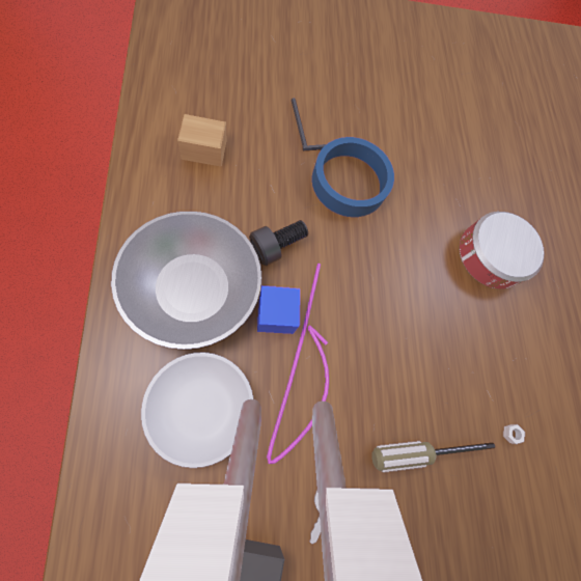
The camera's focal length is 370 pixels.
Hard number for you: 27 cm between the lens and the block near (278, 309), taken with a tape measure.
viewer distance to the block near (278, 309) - 27 cm
